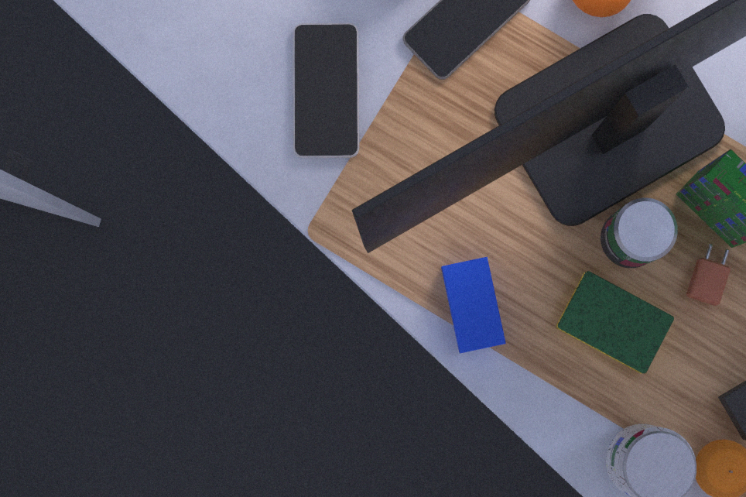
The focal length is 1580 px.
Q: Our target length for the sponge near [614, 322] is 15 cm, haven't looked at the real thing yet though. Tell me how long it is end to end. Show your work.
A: Depth ≈ 171.2 cm
Edges: (570, 298), (659, 346)
Apparent size = sqrt((659 - 570)^2 + (346 - 298)^2) = 101 px
Physical size = depth * apparent size / focal length = 171.2 * 101 / 1580 = 10.9 cm
